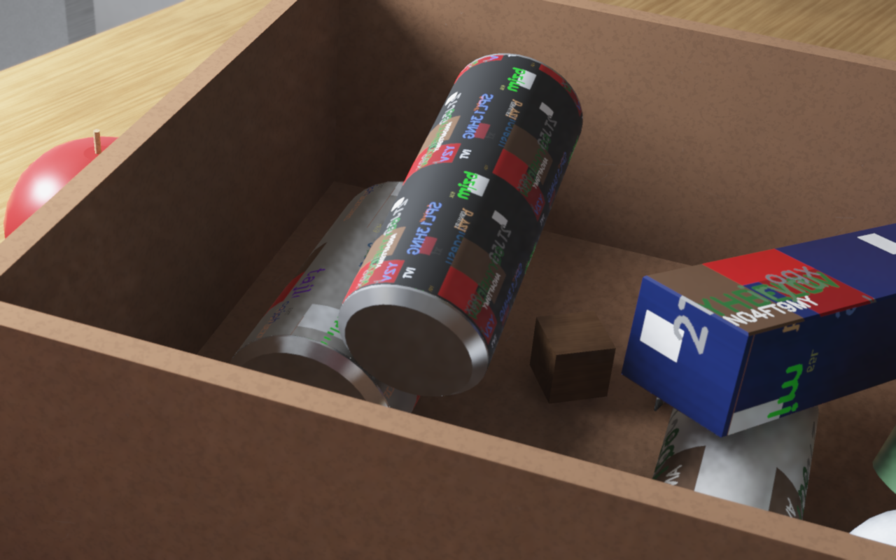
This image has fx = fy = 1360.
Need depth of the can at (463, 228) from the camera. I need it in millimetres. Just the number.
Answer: 454
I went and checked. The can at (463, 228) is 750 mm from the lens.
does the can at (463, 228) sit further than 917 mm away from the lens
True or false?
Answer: False
